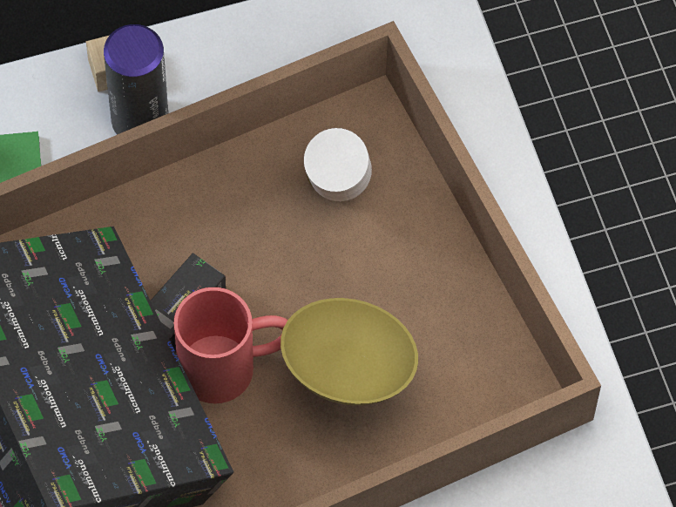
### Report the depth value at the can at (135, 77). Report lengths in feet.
That's 8.6 ft.

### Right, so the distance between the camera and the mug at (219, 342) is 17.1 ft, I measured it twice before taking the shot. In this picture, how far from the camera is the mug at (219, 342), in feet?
It's 17.1 ft away.

